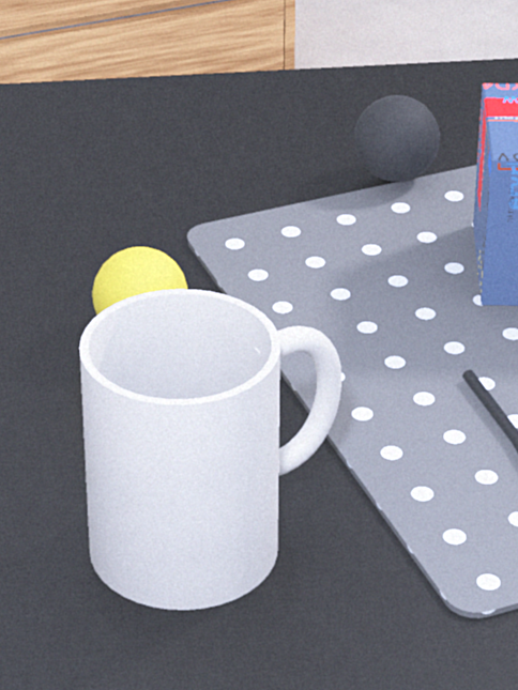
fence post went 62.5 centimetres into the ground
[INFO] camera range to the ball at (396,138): 109.9 centimetres
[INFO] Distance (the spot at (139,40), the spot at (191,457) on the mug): 161.3 centimetres
